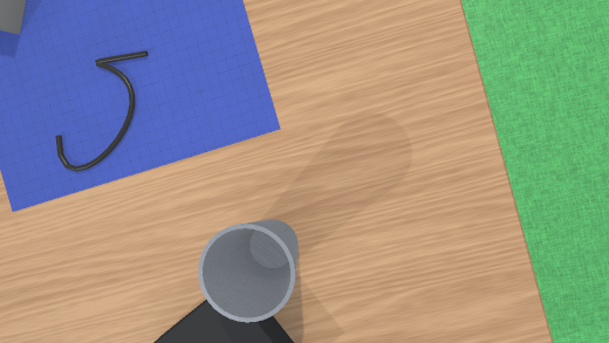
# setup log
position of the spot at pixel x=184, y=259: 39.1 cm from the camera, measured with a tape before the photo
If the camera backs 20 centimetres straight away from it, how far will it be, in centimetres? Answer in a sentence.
That comes to 59.1 centimetres.
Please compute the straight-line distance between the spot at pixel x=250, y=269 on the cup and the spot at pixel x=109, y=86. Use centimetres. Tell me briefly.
21.1 centimetres
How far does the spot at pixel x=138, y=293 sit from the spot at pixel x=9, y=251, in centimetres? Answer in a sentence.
It comes to 13.4 centimetres.
